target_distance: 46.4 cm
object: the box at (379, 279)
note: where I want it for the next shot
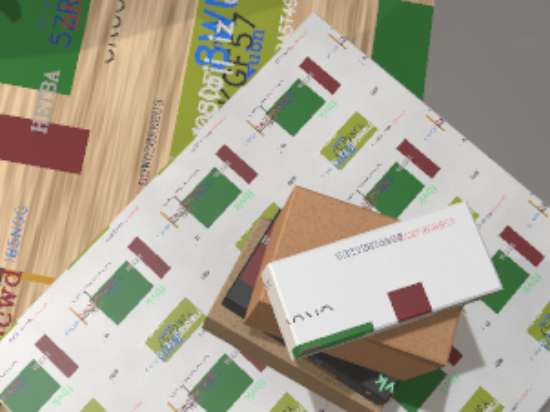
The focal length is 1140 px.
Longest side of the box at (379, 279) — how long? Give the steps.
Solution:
Distance ≈ 36.5 cm
Edges: (276, 313), (483, 245)
Span in pixels = sqrt((483 - 276)^2 + (313 - 245)^2) = 218 px
Actual span = distance * span in pixels / focal length = 36.5 * 218 / 1140 = 7.0 cm
